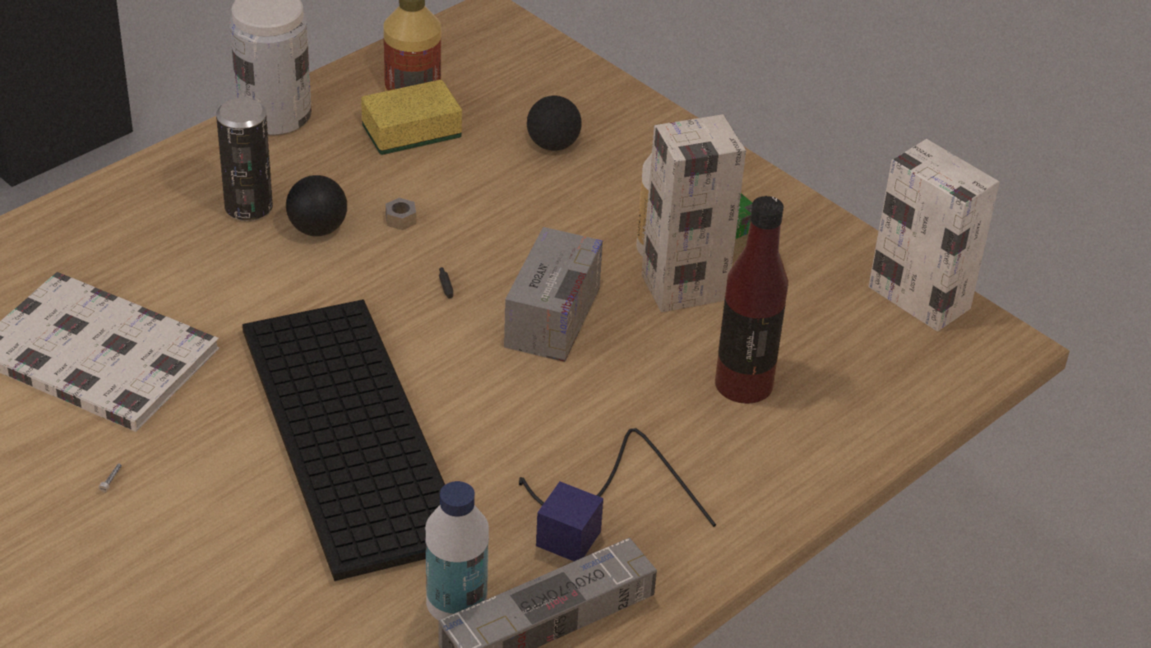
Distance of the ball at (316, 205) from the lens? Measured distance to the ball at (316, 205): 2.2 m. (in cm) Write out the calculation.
Distance from the camera = 220.0 cm (as stated)
So the depth is 220.0 cm.
